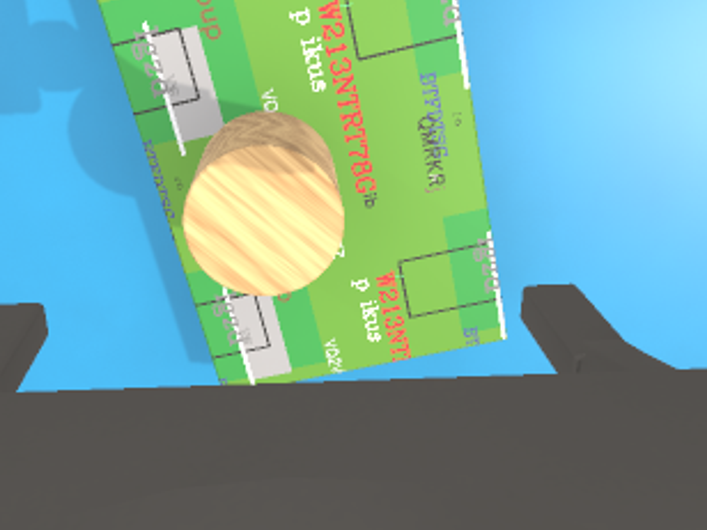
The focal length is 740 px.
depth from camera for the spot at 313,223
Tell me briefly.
193mm, roughly.
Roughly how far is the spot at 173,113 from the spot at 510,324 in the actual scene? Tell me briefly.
Straight line: 146mm.
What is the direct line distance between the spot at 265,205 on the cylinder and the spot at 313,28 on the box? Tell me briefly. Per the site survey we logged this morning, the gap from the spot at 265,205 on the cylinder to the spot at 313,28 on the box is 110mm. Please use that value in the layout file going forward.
The stated value is 110mm.
